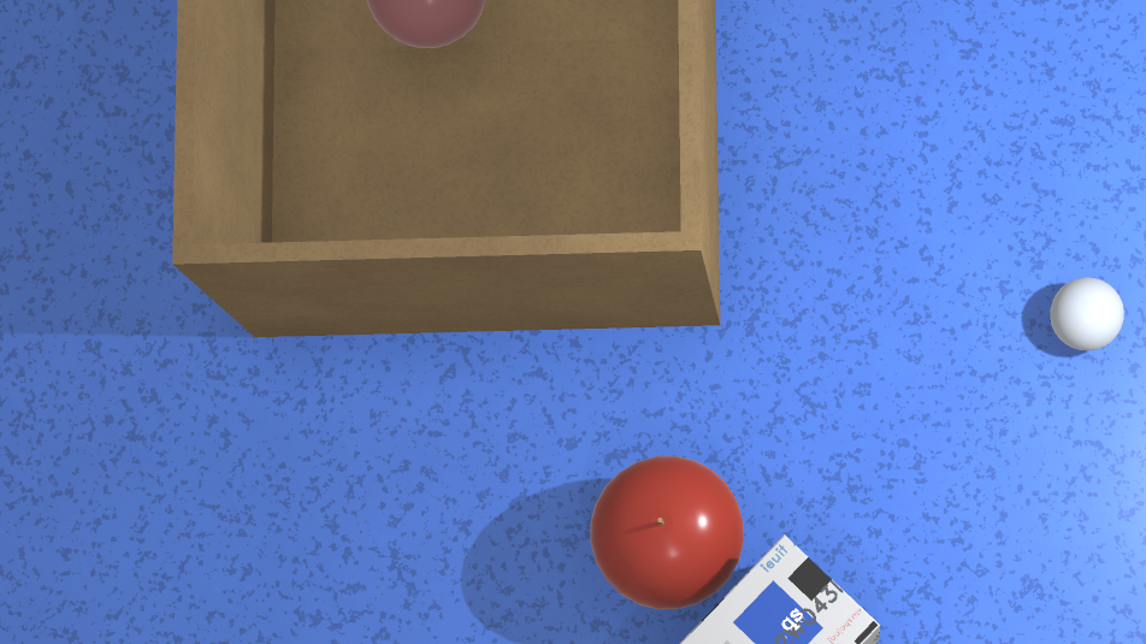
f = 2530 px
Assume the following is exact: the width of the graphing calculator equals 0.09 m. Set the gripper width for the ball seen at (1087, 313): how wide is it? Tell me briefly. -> 0.04 m or so.
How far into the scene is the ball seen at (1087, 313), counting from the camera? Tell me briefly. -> The camera is 1.35 m from the ball seen at (1087, 313).
